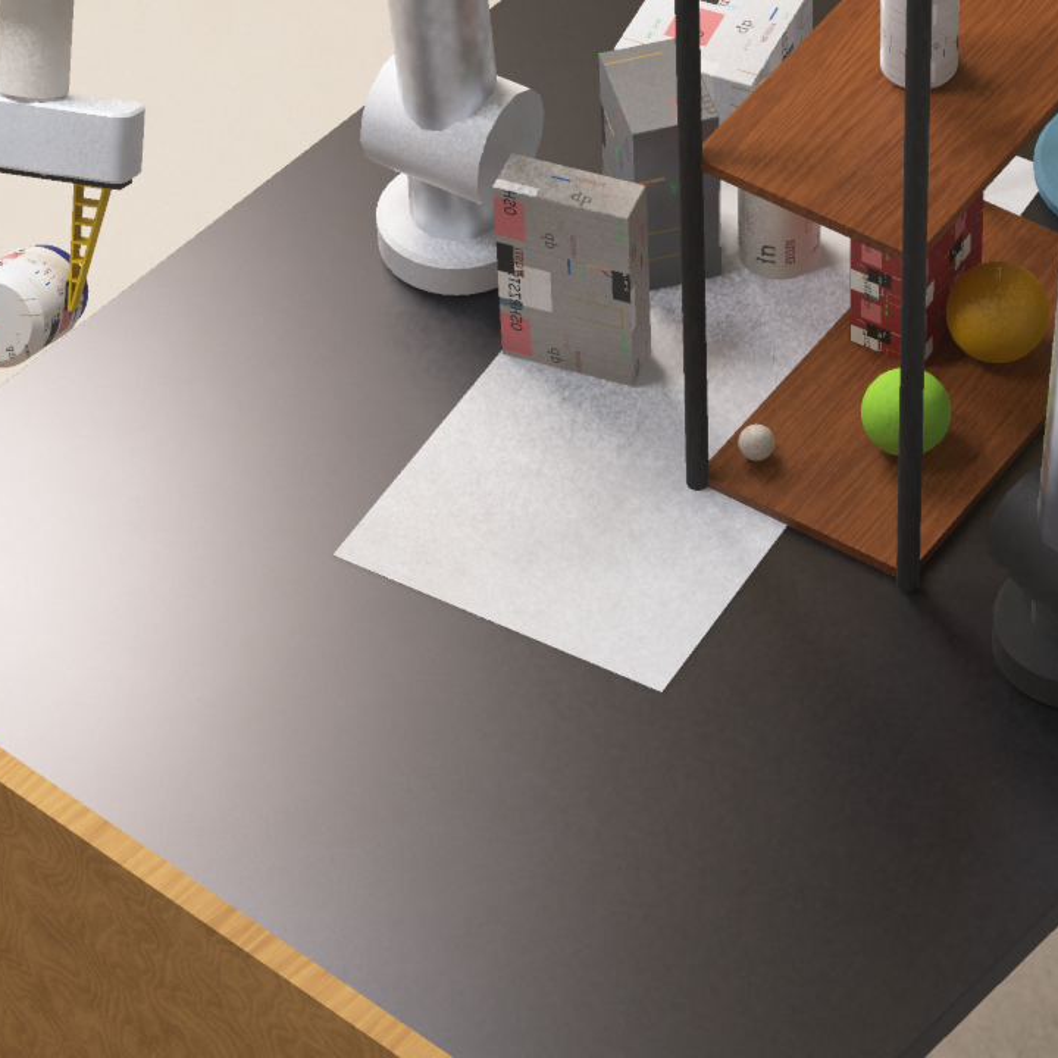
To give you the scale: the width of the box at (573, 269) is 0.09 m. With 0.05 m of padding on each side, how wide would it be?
Going by the figure you gave, it's 0.19 m.

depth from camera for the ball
That's 3.08 m.

